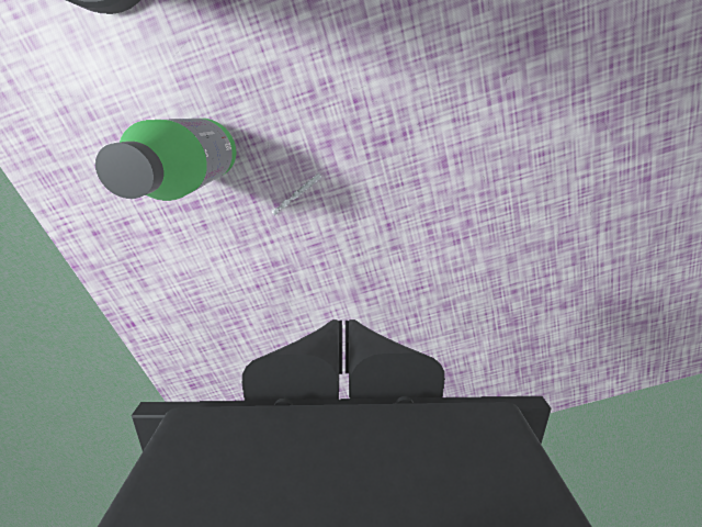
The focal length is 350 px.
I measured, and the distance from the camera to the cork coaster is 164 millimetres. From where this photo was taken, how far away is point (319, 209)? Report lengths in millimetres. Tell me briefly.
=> Roughly 342 millimetres.
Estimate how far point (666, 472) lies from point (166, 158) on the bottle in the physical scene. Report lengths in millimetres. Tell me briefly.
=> roughly 2740 millimetres
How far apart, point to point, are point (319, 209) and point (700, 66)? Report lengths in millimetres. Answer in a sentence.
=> I'd say 364 millimetres.
